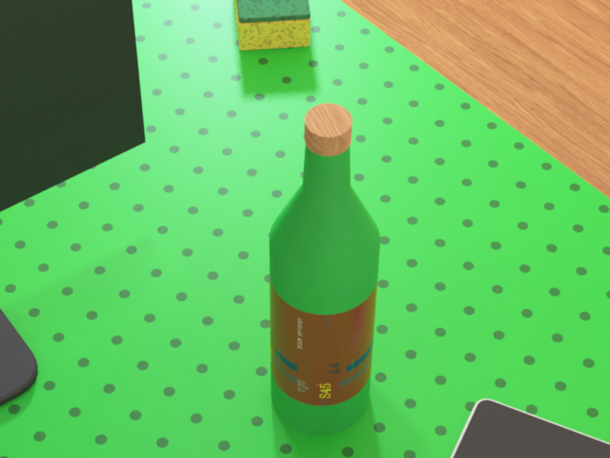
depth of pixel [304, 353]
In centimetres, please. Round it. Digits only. 112
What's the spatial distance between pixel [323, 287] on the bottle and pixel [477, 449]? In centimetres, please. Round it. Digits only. 21
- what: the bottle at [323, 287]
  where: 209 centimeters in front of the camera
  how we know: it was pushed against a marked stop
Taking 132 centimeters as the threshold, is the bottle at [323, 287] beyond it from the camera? yep
